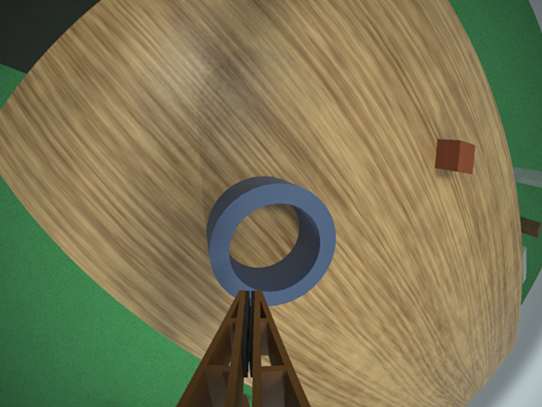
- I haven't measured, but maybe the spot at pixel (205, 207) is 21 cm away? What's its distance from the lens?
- around 23 cm
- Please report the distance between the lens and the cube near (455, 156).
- around 27 cm
